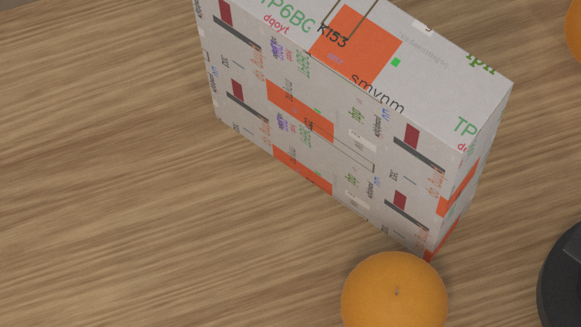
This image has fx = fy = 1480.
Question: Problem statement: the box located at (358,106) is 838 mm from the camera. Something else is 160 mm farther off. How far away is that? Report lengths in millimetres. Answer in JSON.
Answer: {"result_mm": 998}

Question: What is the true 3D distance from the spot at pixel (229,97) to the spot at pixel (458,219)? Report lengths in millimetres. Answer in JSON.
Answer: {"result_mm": 182}

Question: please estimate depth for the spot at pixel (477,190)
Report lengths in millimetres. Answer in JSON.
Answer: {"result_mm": 1049}

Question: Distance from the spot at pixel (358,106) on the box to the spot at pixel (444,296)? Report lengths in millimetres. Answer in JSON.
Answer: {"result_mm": 195}

